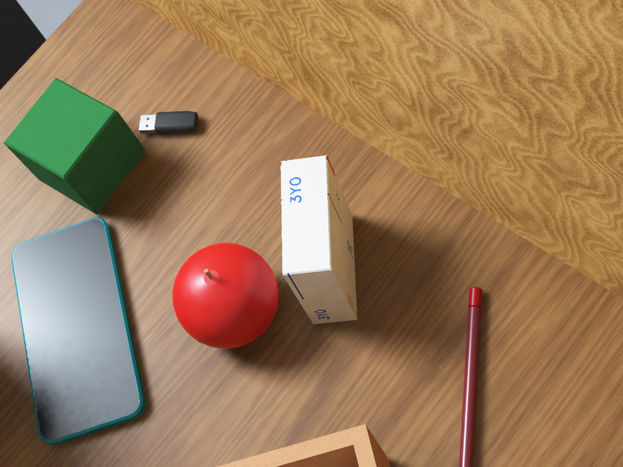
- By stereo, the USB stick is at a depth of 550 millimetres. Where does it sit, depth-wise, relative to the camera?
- 550 millimetres
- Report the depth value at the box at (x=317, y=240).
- 445 millimetres
